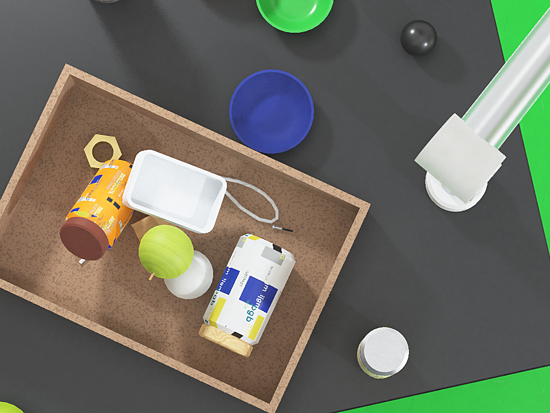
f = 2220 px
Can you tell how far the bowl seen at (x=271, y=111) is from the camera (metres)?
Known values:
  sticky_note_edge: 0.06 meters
2.58 meters
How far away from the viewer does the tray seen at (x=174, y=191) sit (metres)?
2.51 meters
